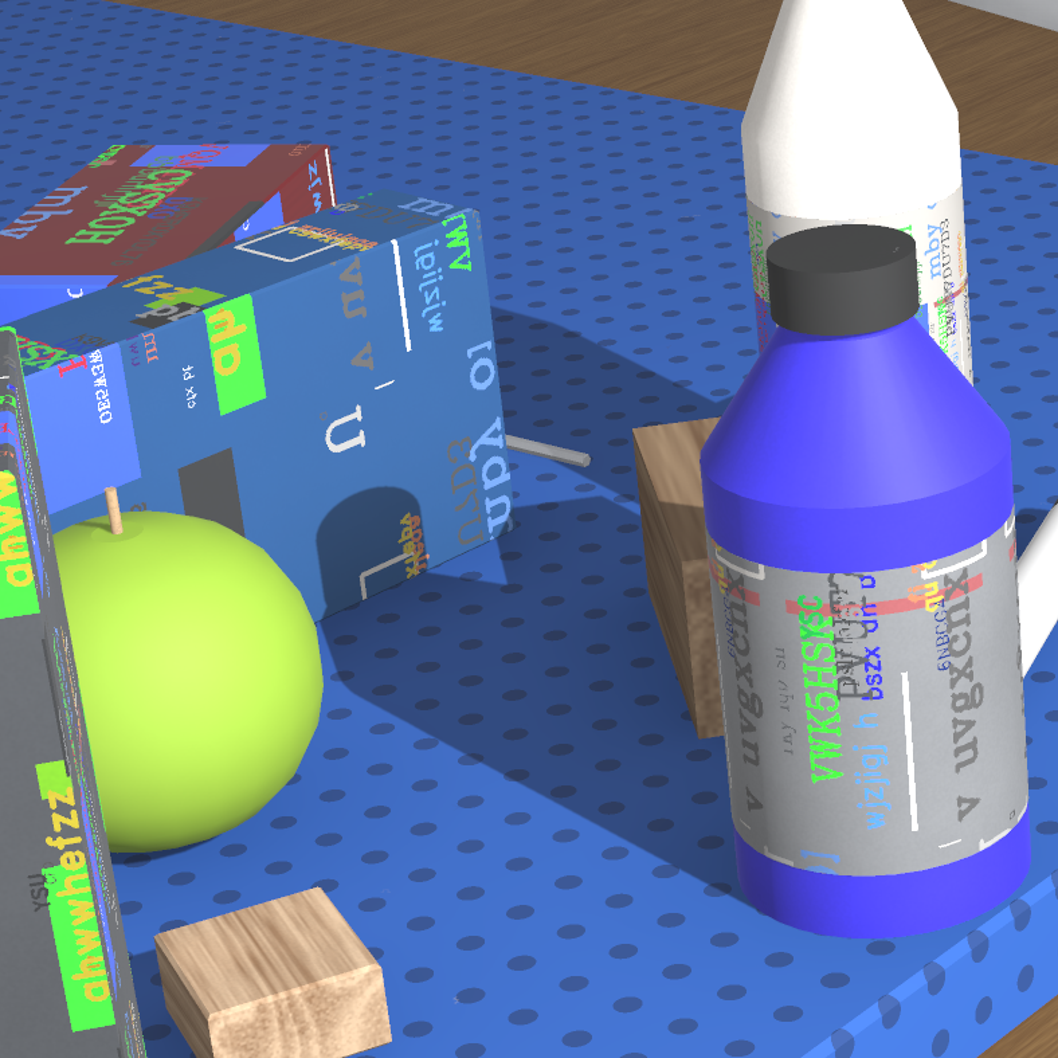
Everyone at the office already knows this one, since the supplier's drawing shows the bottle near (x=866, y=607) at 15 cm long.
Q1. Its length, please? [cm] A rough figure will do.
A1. 15 cm

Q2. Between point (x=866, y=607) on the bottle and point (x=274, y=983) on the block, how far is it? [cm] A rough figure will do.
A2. 14 cm

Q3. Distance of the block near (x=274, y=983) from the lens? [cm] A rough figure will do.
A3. 65 cm

